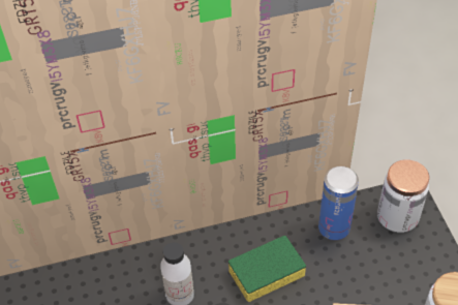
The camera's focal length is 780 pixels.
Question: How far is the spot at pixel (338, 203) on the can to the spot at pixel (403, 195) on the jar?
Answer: 0.4 feet

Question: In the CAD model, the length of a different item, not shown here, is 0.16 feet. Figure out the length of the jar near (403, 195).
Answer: 0.4 feet

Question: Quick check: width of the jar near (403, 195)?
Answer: 0.2 feet

